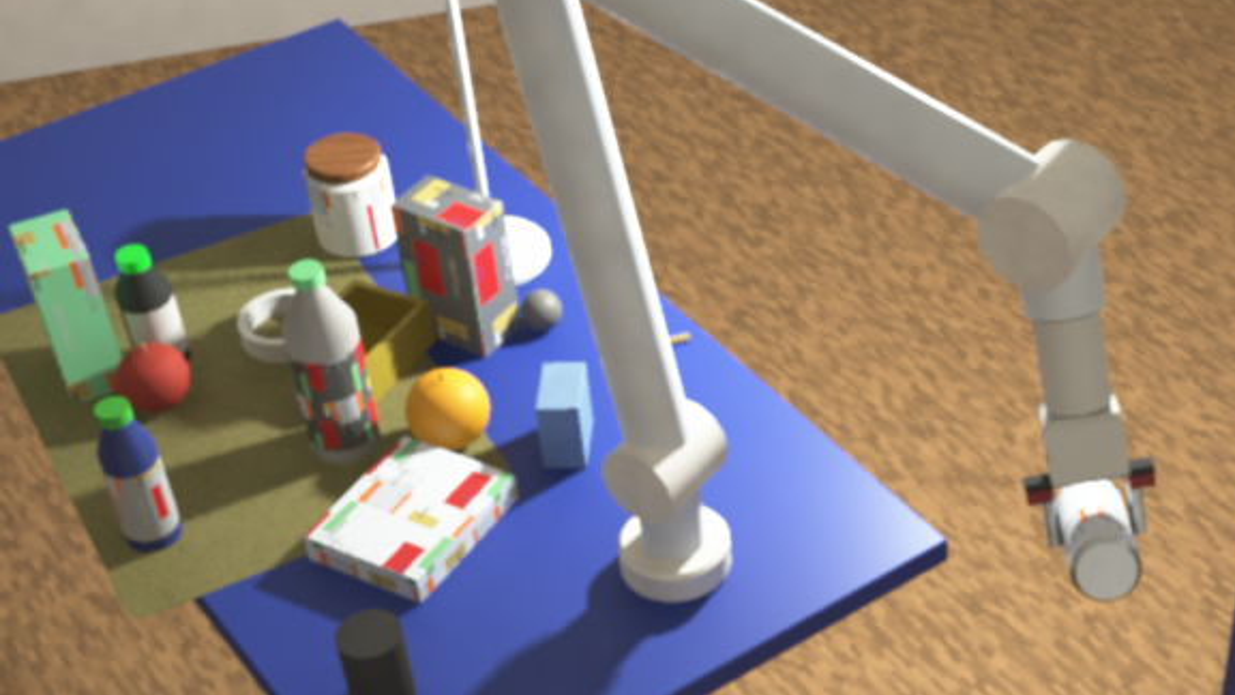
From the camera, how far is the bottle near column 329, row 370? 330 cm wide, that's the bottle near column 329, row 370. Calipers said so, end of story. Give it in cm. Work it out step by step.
330 cm can't be right, so I'll go by the picture.
True size ≈ 6.5 cm
Edges: (293, 369), (362, 352)
Size in the image = √((362 - 293)² + (369 - 352)²) = 71 px
Focal length ≈ 2110 px
Distance from the camera = focal length · true size / size in the image = 2110 · 6.5 / 71 = 193.2 cm
